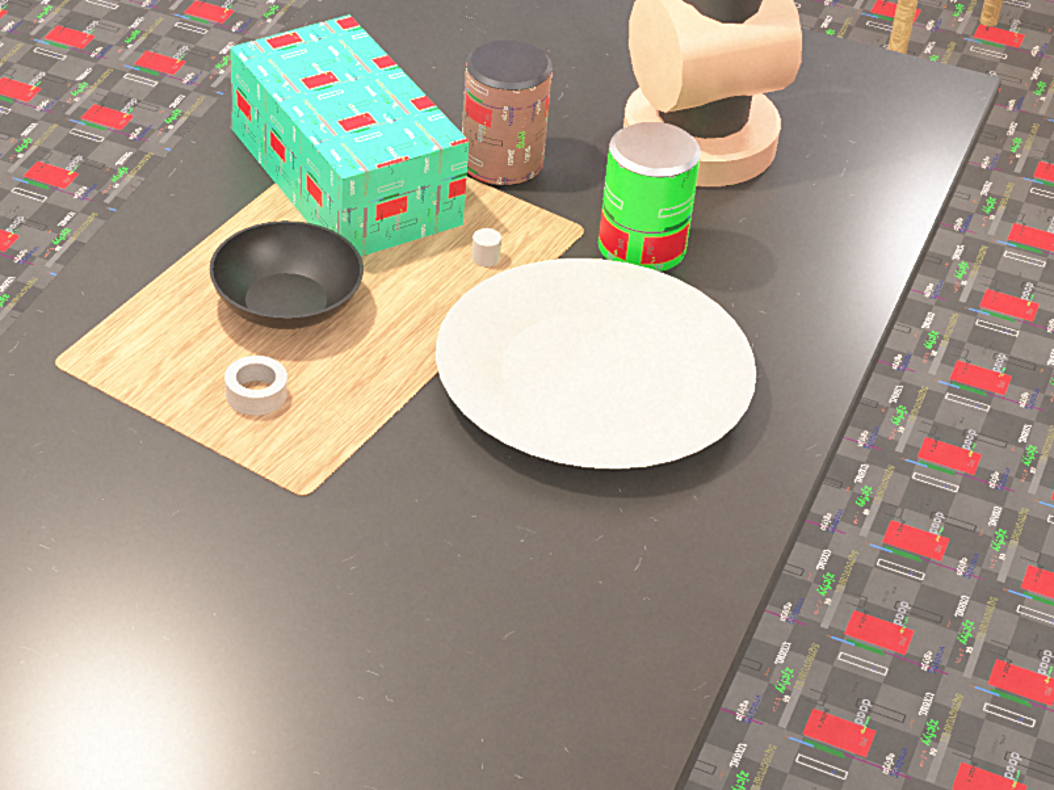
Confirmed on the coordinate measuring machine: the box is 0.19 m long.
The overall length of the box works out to 0.19 m.
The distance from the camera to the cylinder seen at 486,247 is 1.46 m.
